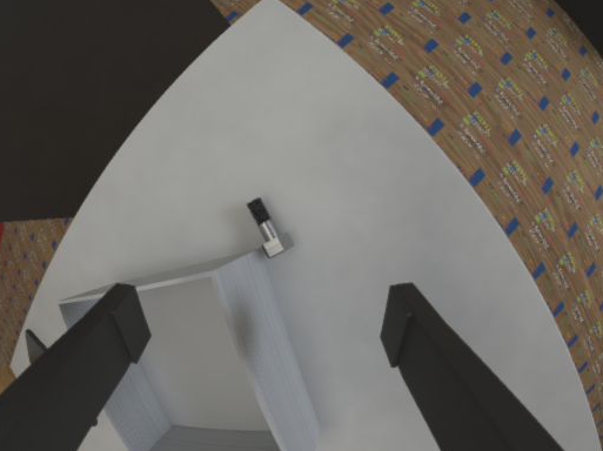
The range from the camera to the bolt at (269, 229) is 0.16 meters.
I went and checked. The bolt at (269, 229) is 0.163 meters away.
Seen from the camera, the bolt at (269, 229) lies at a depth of 0.163 meters.
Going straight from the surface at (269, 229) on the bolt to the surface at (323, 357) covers 0.091 meters.
